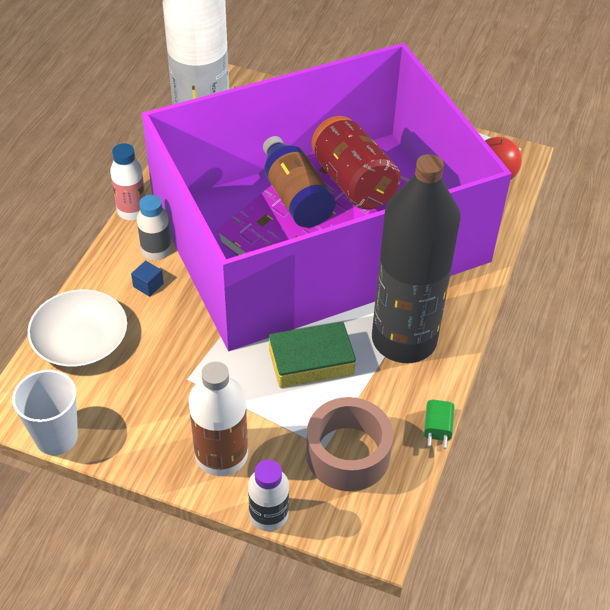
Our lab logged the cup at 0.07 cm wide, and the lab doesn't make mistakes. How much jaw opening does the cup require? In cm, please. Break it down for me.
0.07 cm can't be right, so I'll go by the picture.
Distance from the camera ~ 124.8 cm
Edge pixels: (17, 413), (76, 411)
Size in the image = sqrt((76 - 17)**2 + (413 - 411)**2) = 59 px
Focal length ~ 1070 px
Physical size = distance from the camera * size in the image / focal length = 124.8 * 59 / 1070 = 6.9 cm
